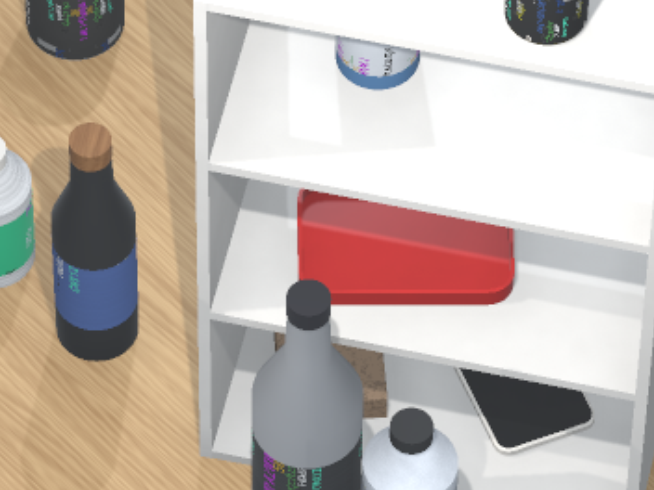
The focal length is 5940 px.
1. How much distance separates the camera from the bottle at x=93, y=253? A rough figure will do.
Close to 4.2 m.
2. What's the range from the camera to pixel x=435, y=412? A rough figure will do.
Depth: 4.2 m.
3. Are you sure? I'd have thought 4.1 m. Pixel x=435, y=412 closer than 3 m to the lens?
no
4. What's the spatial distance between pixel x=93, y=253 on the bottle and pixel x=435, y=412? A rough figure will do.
About 0.3 m, straight-line.
